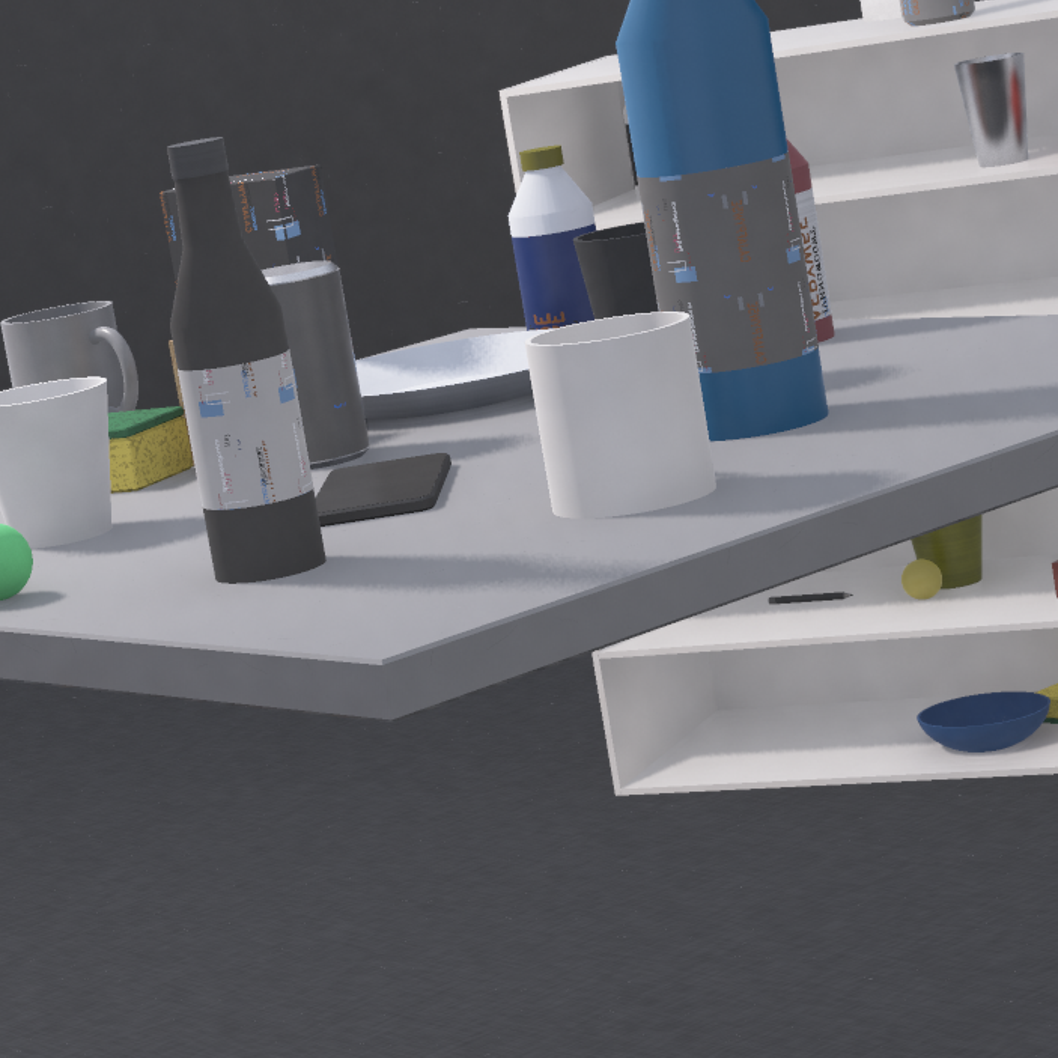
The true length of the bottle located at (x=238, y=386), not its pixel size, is 0.8 ft.
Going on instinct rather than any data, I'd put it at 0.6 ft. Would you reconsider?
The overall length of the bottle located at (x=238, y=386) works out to 0.8 ft.
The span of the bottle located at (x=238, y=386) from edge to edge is 0.2 ft.
